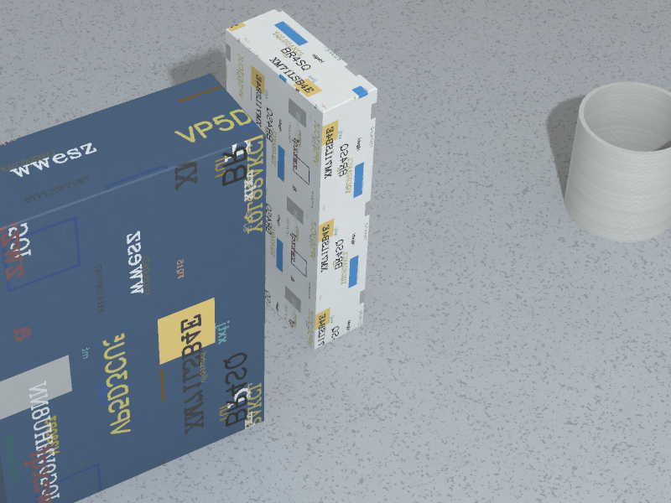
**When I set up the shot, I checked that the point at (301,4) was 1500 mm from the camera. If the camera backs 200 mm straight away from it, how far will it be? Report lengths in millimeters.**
1700 mm

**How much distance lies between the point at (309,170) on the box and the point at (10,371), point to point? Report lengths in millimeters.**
~233 mm

